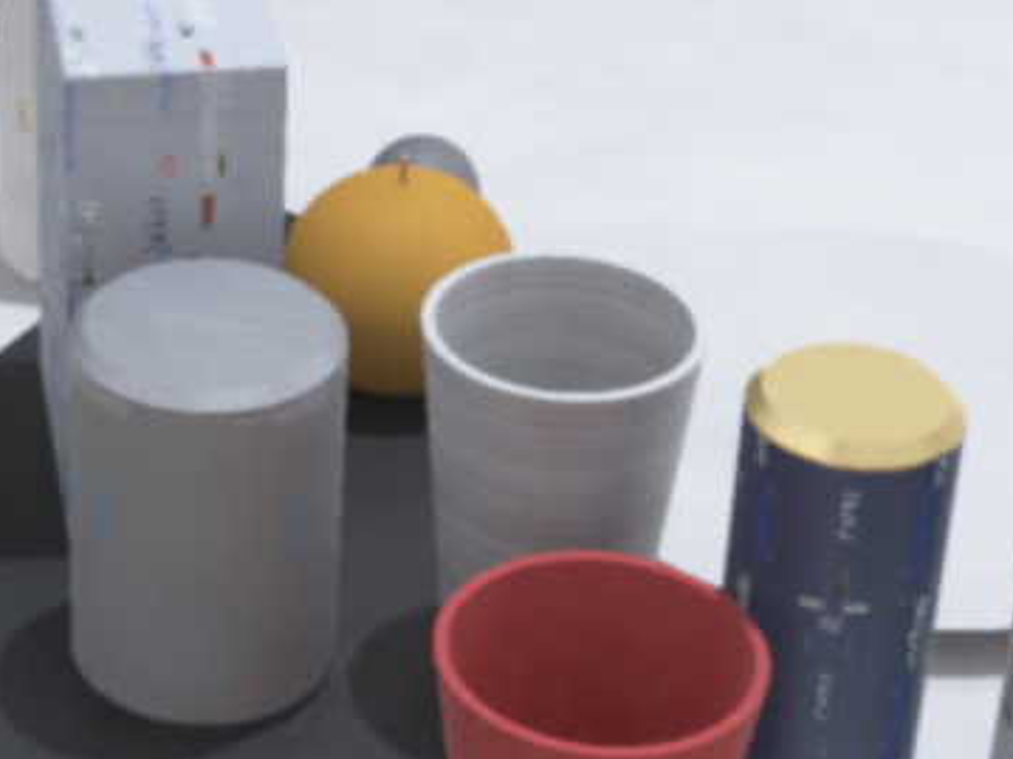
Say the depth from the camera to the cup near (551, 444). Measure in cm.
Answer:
The cup near (551, 444) sits about 83.5 centimeters away.
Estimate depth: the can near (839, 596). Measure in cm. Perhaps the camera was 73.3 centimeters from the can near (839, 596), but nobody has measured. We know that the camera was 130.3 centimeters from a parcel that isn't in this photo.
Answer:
Approximately 78.7 centimeters.
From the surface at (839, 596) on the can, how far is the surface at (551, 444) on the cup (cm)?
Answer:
Close to 8.6 centimeters.
